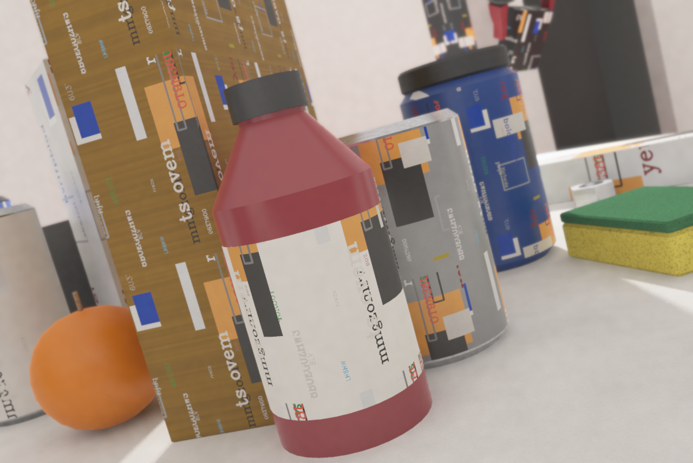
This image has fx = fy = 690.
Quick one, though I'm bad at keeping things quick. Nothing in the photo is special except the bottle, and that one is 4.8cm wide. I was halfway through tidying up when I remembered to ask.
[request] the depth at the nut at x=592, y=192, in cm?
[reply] 45 cm
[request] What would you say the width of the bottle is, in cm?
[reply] 4.8 cm
